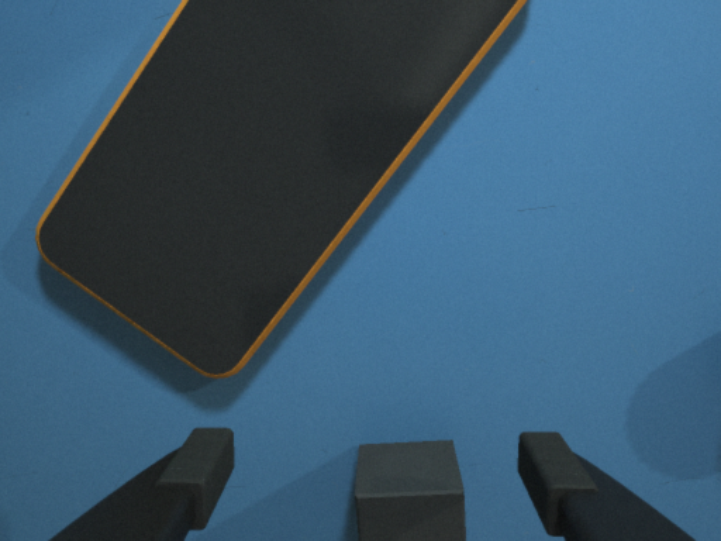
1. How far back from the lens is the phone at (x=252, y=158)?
17.5cm.
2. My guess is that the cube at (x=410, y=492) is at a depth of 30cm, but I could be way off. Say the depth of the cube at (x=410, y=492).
17cm.
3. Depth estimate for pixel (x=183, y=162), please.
17.6cm.
